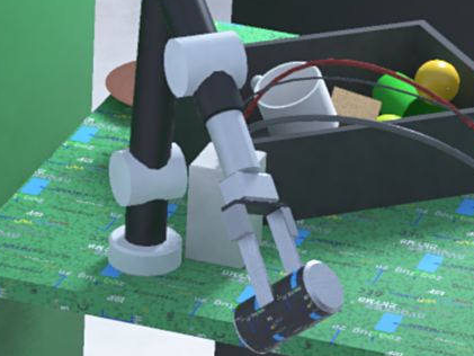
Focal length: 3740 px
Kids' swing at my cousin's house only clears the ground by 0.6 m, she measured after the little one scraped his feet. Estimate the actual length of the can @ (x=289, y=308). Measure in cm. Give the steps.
Depth: about 431.9 cm
Edges: (240, 336), (337, 278)
Apparent size = sqrt((337 - 240)^2 + (336 - 278)^2) = 113 px
True size = depth * apparent size / focal length = 431.9 * 113 / 3740 = 13.0 cm
